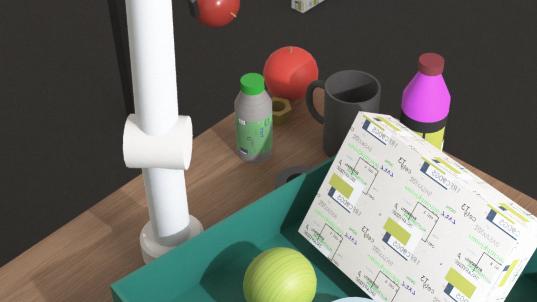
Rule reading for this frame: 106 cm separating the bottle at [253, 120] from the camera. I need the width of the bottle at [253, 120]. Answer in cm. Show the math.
Depth ≈ 106.0 cm, as given
Opposite edges: (235, 118), (271, 117)
Span in pixels = sqrt((271 - 235)^2 + (118 - 117)^2) = 36 px
Focal length ≈ 780 px
Actual span = depth * span in pixels / focal length = 106.0 * 36 / 780 = 4.9 cm
